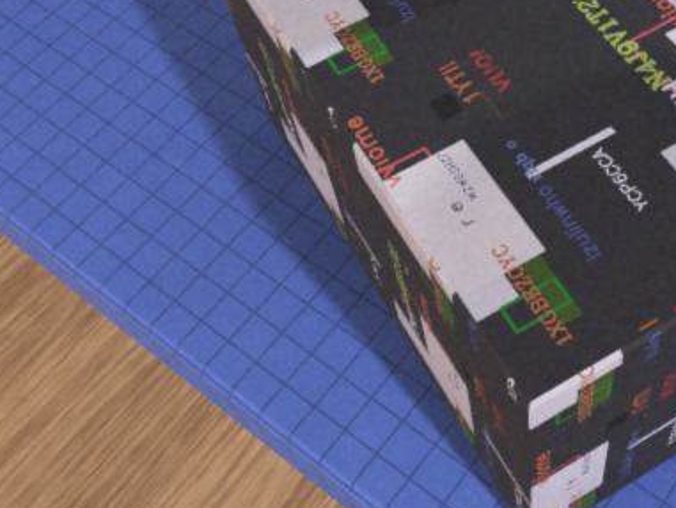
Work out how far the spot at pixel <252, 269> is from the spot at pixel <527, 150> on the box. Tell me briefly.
~10 cm
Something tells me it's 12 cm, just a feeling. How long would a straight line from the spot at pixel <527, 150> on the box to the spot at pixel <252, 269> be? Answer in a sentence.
It comes to 10 cm.
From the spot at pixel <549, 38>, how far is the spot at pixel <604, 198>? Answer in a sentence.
I get 3 cm.
